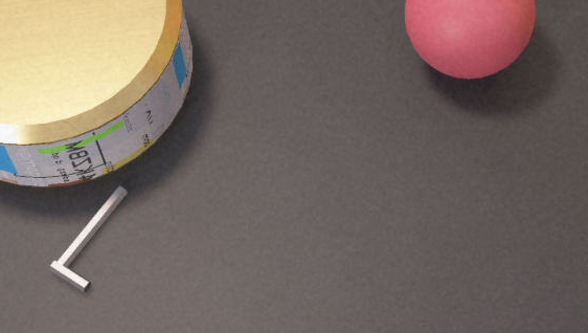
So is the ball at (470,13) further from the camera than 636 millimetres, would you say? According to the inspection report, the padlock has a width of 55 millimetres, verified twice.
no
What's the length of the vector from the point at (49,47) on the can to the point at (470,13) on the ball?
124 millimetres
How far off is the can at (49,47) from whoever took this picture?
407 millimetres
